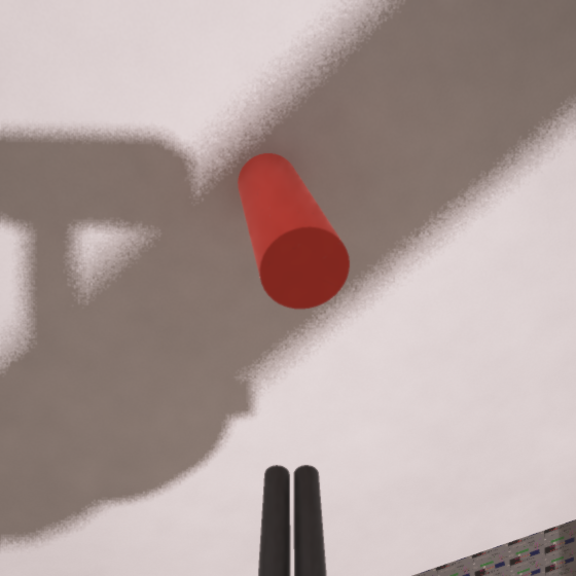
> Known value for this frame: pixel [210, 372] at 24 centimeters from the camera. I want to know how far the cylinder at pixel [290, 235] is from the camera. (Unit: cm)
12.4
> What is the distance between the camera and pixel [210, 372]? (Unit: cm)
24
